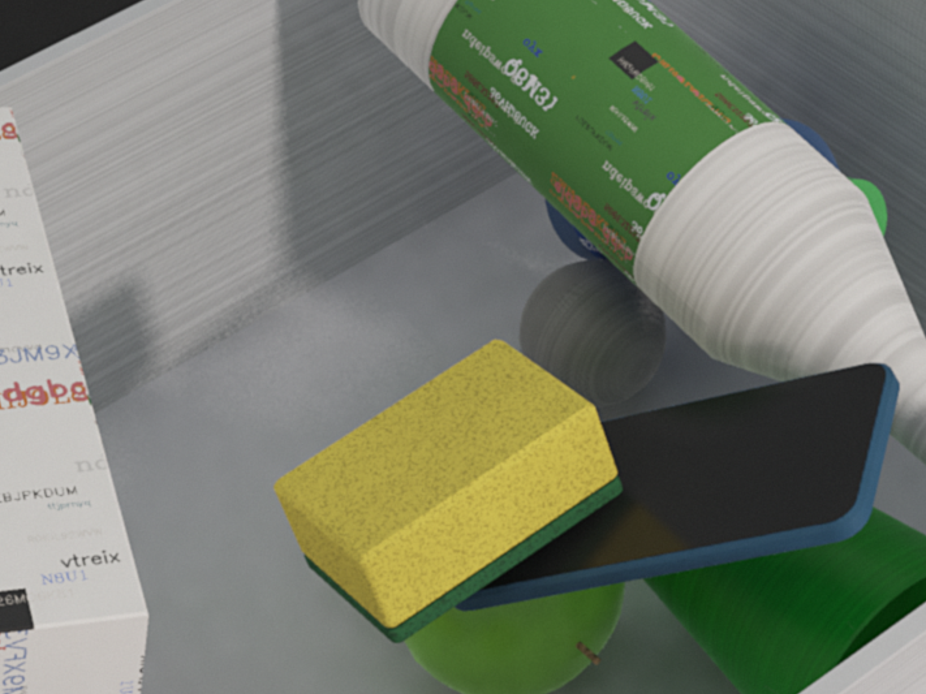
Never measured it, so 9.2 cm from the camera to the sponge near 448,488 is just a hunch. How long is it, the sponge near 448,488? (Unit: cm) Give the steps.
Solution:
Distance ~ 91.2 cm
Endpoints: (317, 575), (582, 399)
Span in pixels = sqrt((582 - 317)**2 + (575 - 399)**2) = 318 px
Focal length ~ 2870 px
Physical span = distance * span in pixels / focal length = 91.2 * 318 / 2870 = 10.1 cm
